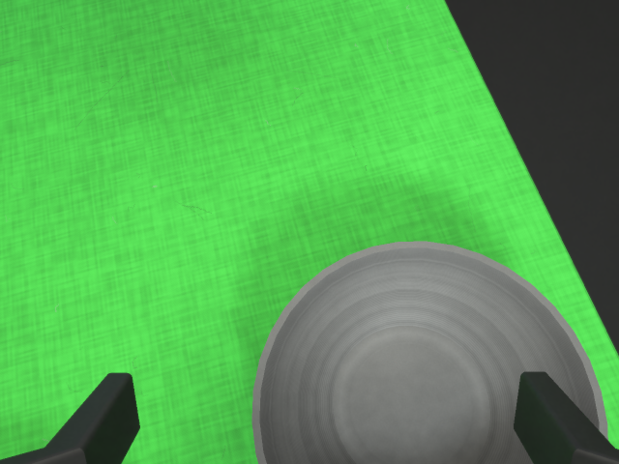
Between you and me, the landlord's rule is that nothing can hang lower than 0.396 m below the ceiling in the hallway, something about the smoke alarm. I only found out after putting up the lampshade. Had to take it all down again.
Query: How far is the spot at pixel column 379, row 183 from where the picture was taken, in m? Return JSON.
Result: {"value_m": 0.253}
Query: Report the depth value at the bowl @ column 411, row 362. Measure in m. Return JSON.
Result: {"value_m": 0.217}
